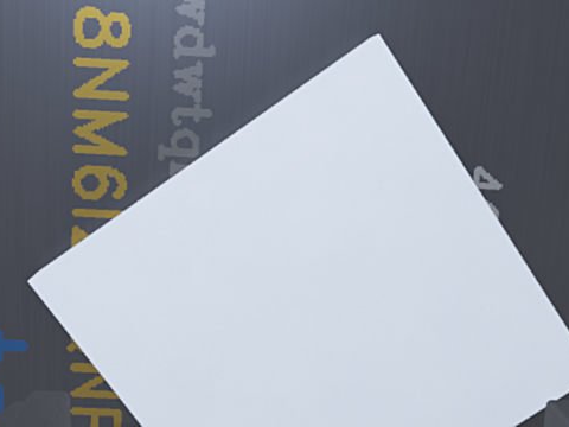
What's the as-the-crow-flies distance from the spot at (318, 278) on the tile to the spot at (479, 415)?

5.3 cm

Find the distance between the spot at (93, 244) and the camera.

15.2 cm

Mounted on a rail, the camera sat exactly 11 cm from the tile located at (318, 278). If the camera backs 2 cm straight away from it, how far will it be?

13 cm

